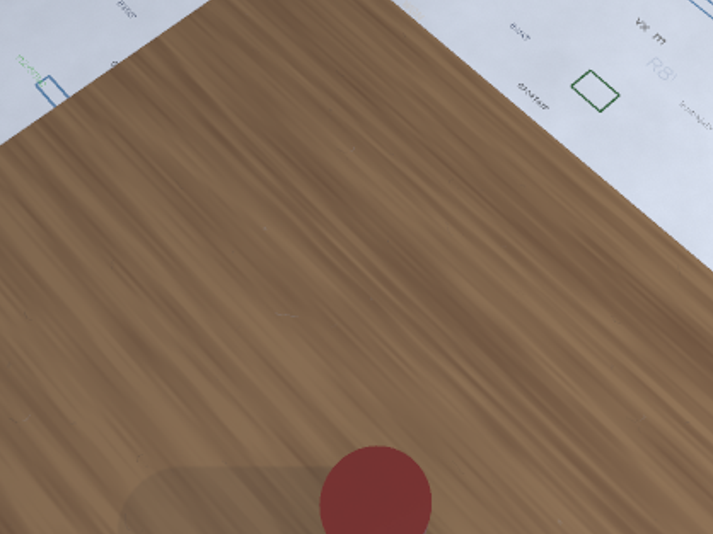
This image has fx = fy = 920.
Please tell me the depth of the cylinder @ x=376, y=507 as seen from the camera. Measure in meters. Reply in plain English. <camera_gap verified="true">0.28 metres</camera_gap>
Seen from the camera, the cylinder @ x=376, y=507 lies at a depth of 0.28 m.
